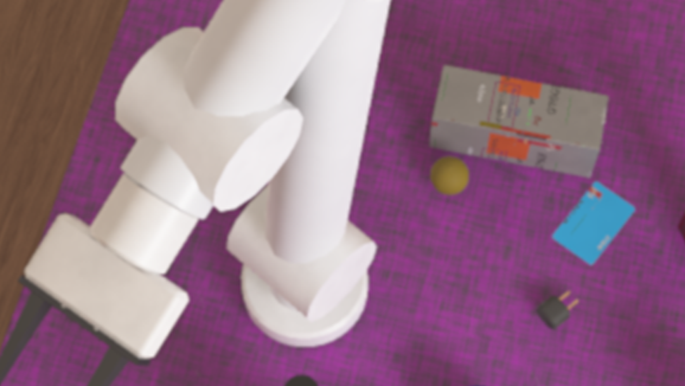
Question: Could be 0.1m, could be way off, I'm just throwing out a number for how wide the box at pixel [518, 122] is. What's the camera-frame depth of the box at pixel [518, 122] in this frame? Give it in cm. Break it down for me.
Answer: Physical span ≈ 9.1 cm
Edges: (510, 162), (525, 82)
Apparent span = √((525 − 510)² + (162 − 82)²) = 81 px
Focal length ≈ 1430 px
Depth = focal length × physical span / apparent span = 1430 × 9.1 / 81 = 160.7 cm
